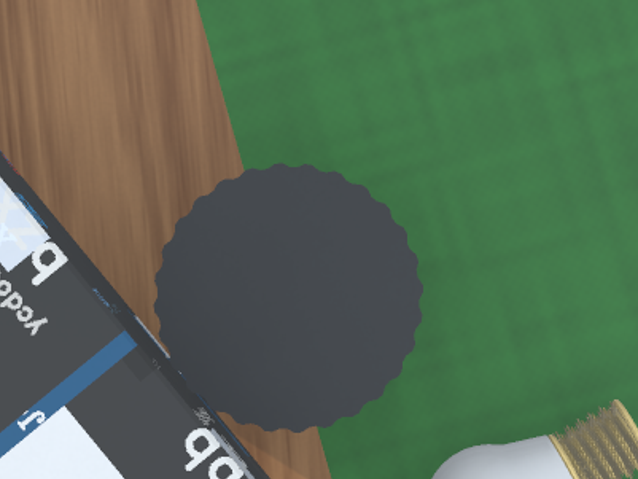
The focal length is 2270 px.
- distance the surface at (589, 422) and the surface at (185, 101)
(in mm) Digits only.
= 92
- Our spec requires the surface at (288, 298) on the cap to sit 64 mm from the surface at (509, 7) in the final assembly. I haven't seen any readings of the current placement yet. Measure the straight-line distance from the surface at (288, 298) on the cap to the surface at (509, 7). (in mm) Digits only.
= 68
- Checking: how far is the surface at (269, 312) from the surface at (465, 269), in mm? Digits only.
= 40
